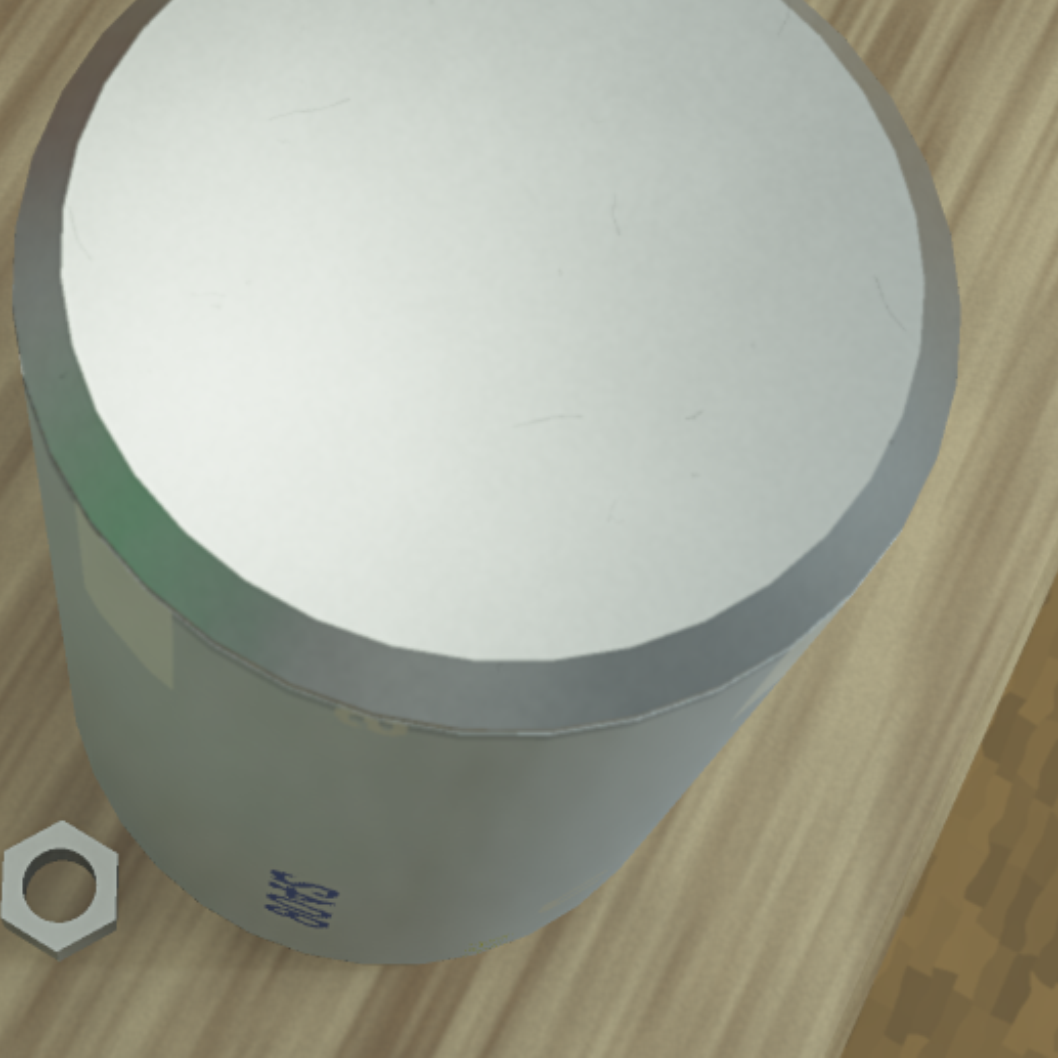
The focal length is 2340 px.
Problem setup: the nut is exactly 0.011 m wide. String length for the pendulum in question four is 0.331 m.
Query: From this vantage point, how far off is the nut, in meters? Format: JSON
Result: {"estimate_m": 0.226}
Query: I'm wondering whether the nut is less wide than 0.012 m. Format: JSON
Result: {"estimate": true}
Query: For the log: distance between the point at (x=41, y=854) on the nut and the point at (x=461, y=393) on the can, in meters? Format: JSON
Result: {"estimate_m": 0.095}
